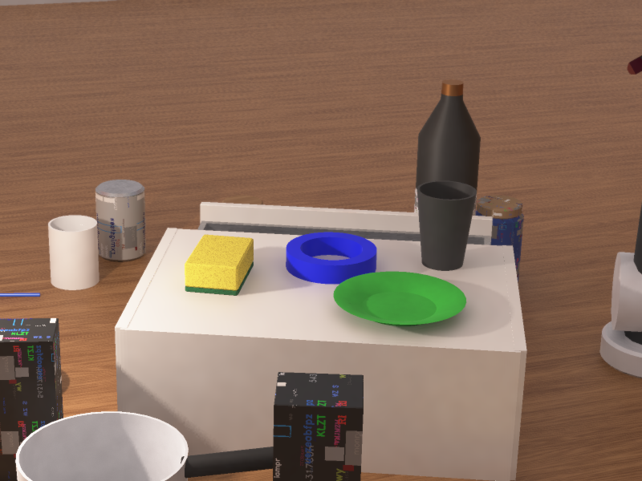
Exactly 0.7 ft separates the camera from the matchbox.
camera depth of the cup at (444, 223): 5.4 ft
